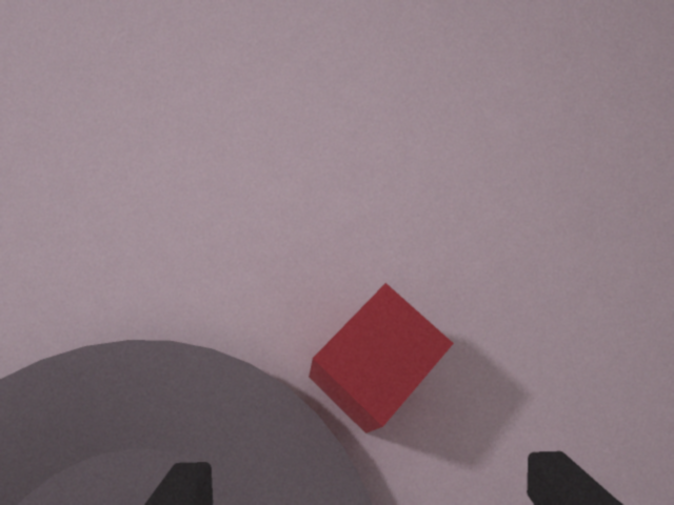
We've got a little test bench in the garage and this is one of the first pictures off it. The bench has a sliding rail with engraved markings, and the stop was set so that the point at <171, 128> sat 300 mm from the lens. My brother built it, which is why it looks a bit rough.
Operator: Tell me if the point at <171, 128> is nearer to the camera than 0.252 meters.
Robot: No.
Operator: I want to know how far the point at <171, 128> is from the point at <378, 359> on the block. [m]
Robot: It comes to 0.191 meters.
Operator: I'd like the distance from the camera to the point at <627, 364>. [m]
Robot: The depth is 0.267 meters.
